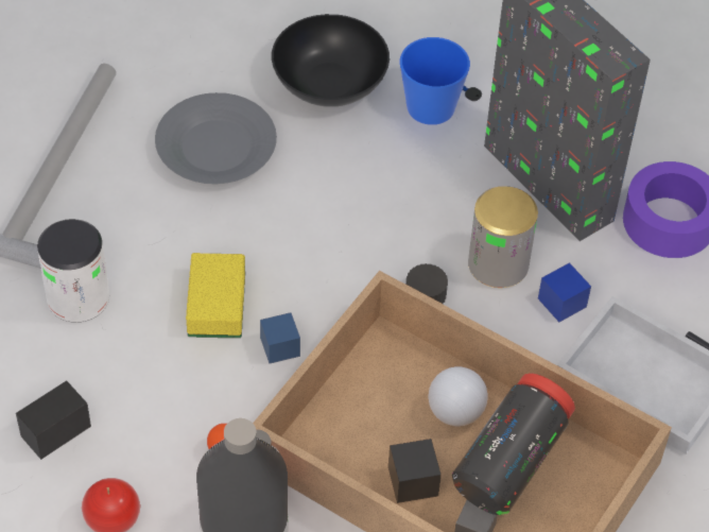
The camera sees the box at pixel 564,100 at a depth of 2.11 metres.
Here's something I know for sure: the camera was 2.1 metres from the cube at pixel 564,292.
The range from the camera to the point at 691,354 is 2.09 metres.
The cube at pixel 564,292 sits 2.1 metres from the camera.
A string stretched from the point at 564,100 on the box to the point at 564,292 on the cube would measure 0.22 metres.
